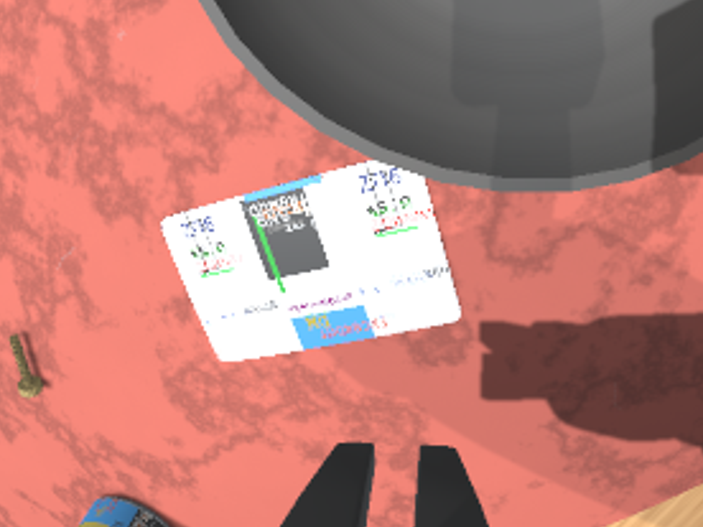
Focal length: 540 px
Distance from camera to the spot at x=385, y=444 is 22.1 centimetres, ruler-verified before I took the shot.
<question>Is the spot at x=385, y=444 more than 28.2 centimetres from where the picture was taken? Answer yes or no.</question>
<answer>No</answer>
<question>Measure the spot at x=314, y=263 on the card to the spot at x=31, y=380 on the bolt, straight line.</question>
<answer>17.5 centimetres</answer>
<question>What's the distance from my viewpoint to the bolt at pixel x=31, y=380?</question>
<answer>24.5 centimetres</answer>
